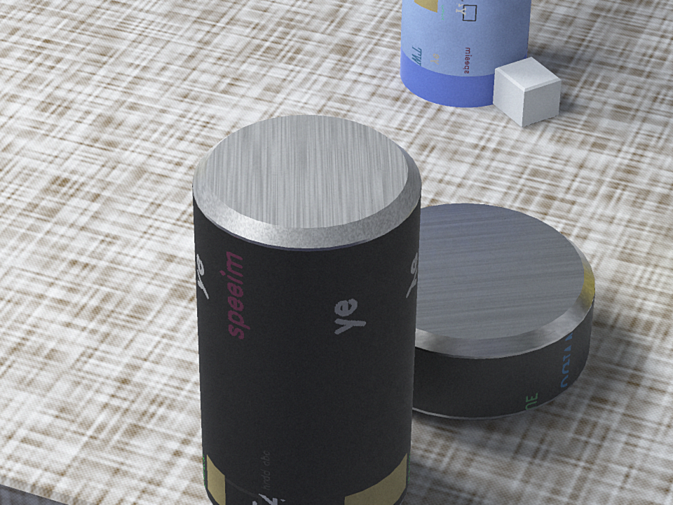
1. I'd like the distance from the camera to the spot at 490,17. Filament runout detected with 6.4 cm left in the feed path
The camera is 82.4 cm from the spot at 490,17.
